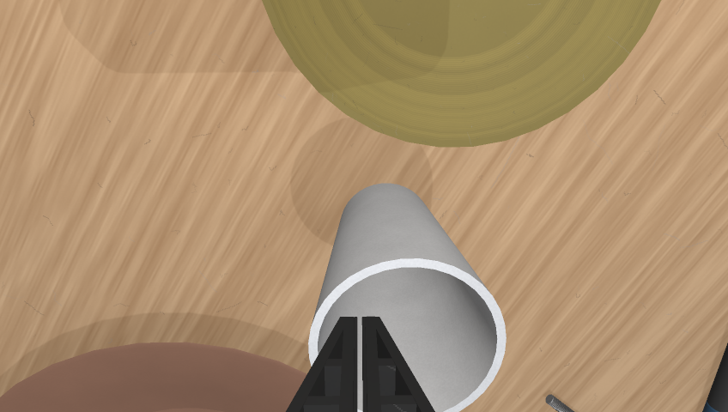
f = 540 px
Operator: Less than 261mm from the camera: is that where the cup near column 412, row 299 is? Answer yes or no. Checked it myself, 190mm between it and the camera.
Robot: yes
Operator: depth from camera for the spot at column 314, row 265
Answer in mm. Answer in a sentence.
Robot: That's 216mm.
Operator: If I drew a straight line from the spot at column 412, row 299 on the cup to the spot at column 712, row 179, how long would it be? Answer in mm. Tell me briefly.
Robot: 126mm
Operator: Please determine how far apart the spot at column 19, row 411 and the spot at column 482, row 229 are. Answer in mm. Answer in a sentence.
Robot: It comes to 199mm.
